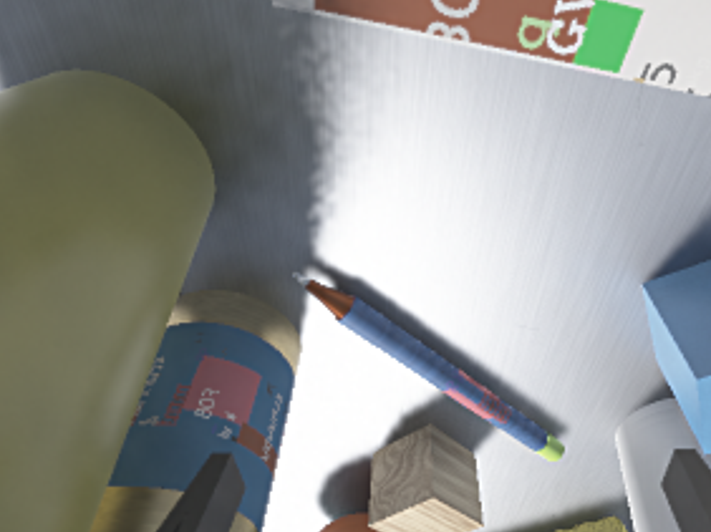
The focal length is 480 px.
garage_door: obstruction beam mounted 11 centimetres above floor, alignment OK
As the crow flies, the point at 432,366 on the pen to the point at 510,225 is 6 centimetres.
